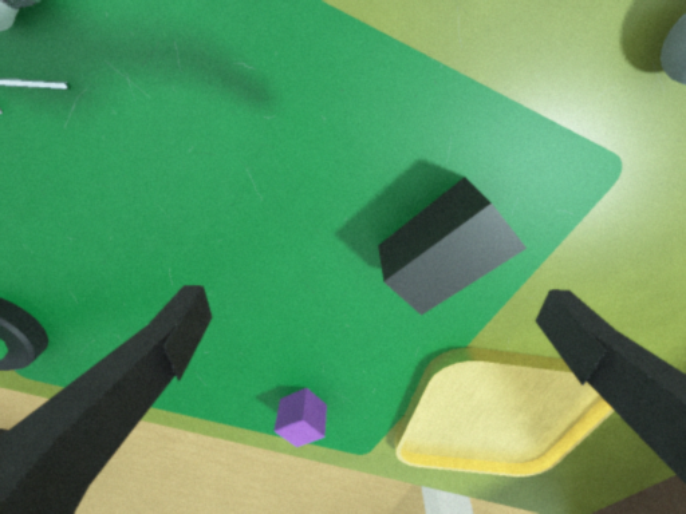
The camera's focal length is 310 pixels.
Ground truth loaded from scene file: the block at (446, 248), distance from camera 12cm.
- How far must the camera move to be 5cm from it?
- It works out to 7cm.
